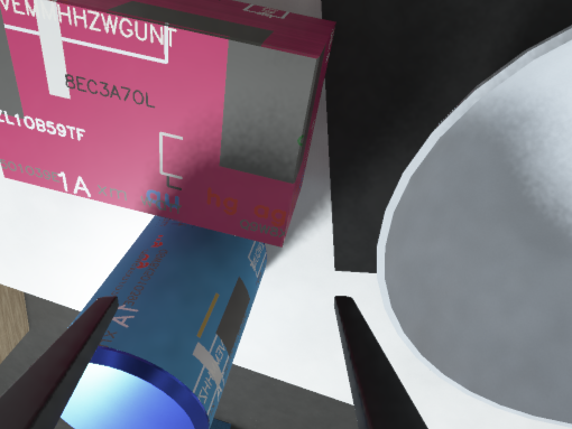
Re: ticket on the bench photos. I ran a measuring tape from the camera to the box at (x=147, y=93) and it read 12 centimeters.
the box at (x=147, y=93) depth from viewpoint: 12 centimeters
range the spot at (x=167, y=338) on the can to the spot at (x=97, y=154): 6.2 centimeters
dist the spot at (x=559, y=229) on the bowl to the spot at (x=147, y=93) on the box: 15.2 centimeters
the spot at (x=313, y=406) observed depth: 113.4 centimeters
